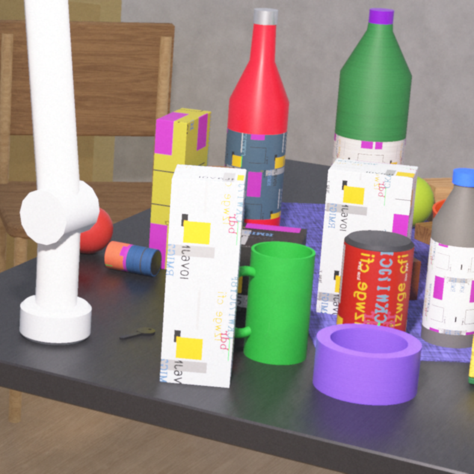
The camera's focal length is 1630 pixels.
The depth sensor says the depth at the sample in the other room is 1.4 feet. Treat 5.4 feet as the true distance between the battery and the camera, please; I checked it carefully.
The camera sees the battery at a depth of 5.4 feet.
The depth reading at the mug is 4.6 feet.
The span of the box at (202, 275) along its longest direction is 0.6 feet.
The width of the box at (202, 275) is 0.2 feet.
